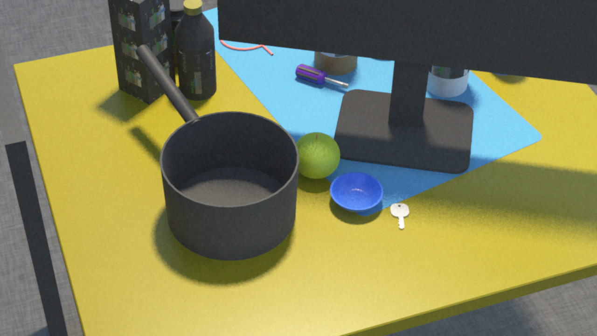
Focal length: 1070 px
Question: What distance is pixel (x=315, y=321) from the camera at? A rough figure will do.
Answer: 1.5 m

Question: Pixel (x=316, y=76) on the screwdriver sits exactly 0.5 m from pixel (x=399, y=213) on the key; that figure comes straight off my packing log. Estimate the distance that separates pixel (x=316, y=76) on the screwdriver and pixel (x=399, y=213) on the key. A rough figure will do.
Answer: 0.5 m

